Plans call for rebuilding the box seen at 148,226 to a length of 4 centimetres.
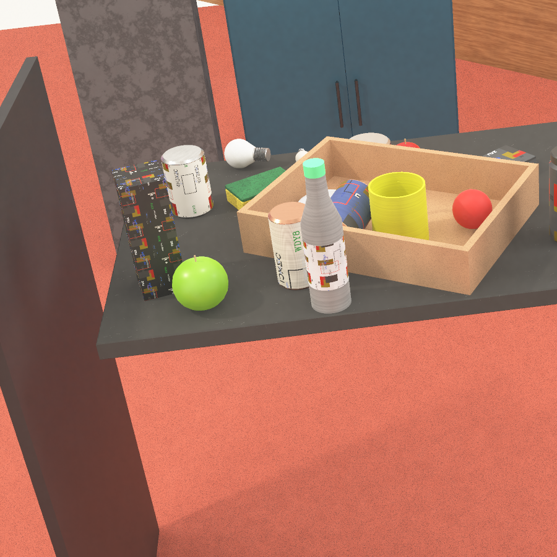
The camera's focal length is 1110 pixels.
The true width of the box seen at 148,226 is 7 centimetres.
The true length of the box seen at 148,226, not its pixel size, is 21 centimetres.
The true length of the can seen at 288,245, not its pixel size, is 13 centimetres.
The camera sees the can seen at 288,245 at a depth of 165 centimetres.
